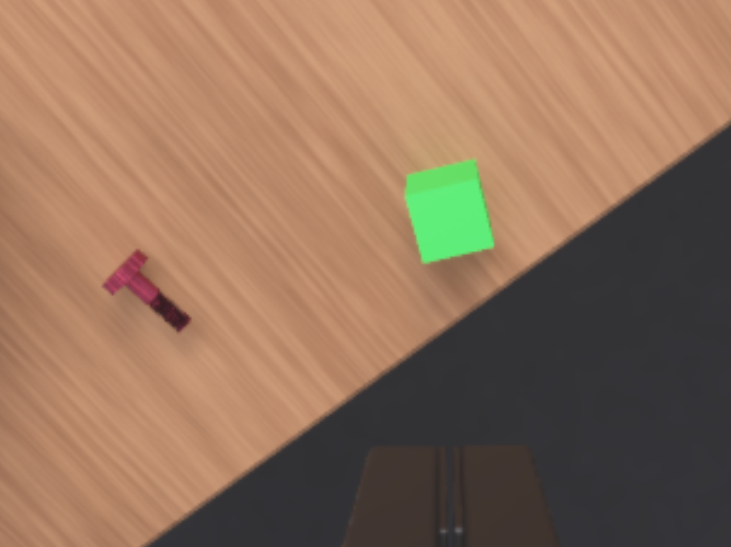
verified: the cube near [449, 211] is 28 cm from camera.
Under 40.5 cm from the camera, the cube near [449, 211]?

Yes.

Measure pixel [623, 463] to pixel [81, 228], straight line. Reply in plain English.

I get 82.9 cm.

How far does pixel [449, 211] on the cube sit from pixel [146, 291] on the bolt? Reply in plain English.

It comes to 9.1 cm.

